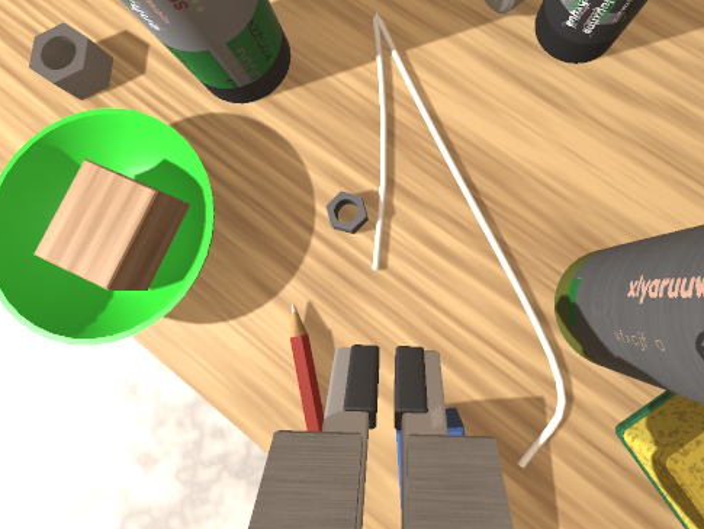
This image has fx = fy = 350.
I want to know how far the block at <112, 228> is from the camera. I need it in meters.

0.178

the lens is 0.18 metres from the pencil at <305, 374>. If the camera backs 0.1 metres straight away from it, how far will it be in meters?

0.28

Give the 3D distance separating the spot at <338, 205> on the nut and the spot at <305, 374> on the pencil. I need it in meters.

0.089

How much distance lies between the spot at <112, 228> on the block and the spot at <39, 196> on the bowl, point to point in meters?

0.062

